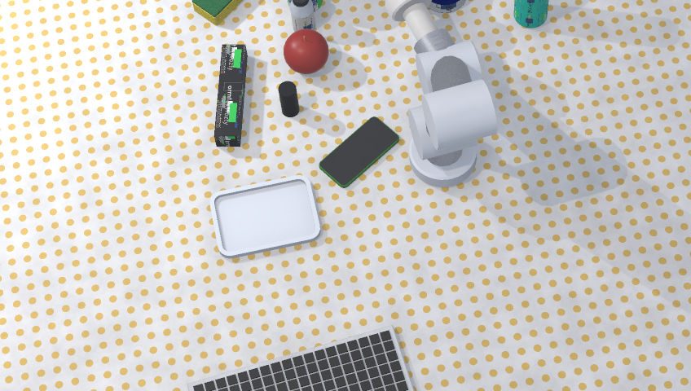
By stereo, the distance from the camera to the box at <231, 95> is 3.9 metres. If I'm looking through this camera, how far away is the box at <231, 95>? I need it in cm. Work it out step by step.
Distance ≈ 390.0 cm (as stated)
There's nothing to calculate: the depth is 390.0 cm.
